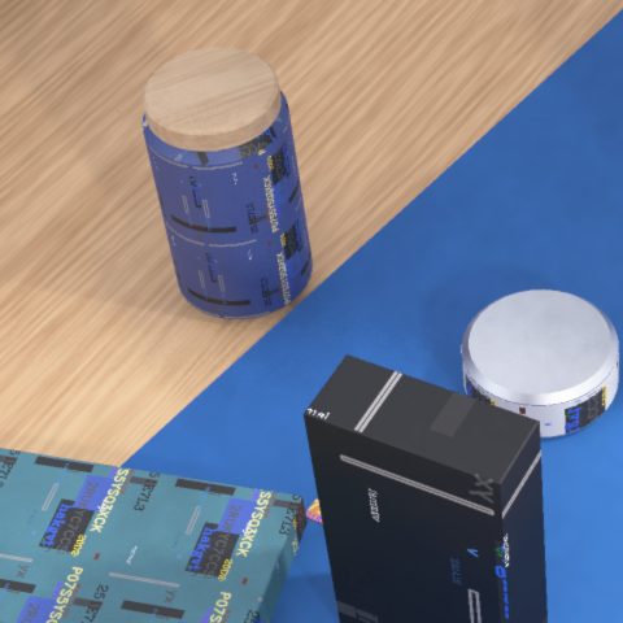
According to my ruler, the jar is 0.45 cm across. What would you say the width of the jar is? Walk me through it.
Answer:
0.45 cm can't be right, so I'll go by the picture.
Depth ≈ 105.3 cm
Endpoints: (158, 199), (297, 167)
Apparent span = √((297 − 158)² + (199 − 167)²) = 143 px
Focal length ≈ 1930 px
Physical span = depth × apparent span / focal length = 105.3 × 143 / 1930 = 7.8 cm
